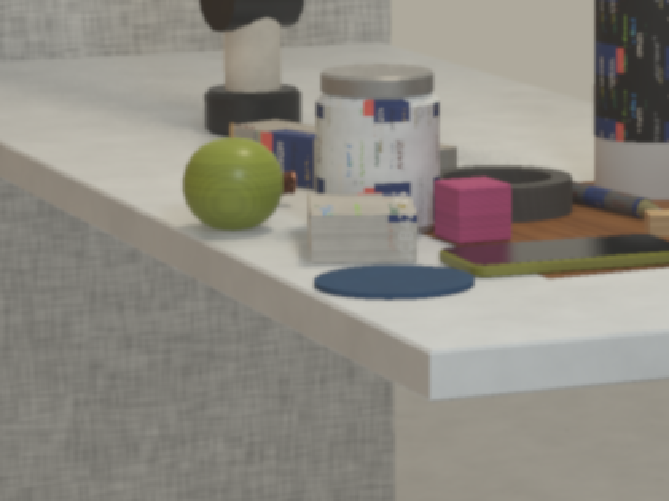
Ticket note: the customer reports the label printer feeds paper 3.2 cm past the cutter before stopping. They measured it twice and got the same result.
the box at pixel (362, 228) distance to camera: 222 cm.
